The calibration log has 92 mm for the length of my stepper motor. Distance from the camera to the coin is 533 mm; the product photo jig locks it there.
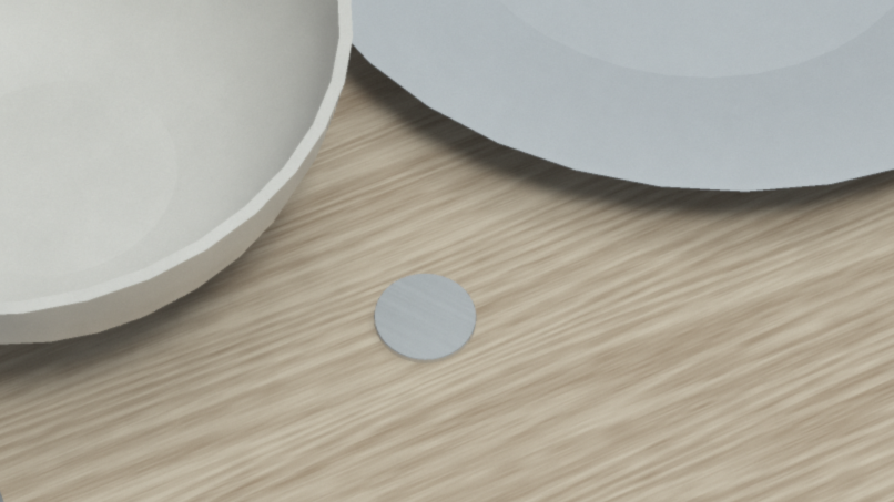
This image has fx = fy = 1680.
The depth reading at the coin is 533 mm.
